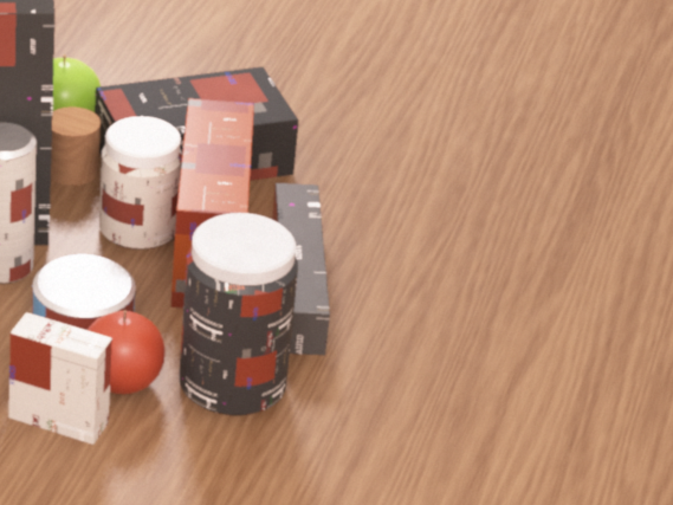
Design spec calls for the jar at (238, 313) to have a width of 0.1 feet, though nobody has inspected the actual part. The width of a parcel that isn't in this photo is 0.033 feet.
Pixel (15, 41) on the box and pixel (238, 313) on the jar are 1 foot apart.
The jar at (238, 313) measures 0.3 feet across.
